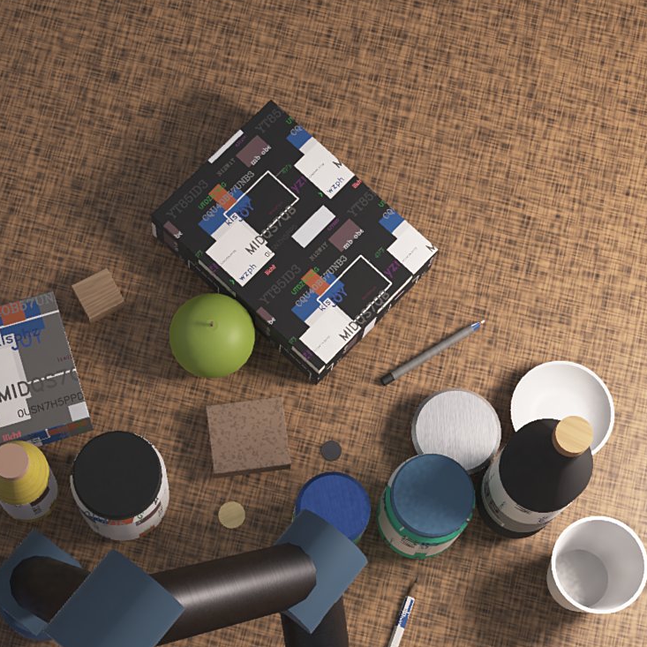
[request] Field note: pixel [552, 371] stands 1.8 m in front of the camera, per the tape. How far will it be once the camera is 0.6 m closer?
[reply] 1.2 m
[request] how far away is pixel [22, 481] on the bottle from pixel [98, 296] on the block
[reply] 0.25 m
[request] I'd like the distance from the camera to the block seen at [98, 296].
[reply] 1.8 m
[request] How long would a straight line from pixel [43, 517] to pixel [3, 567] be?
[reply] 0.14 m
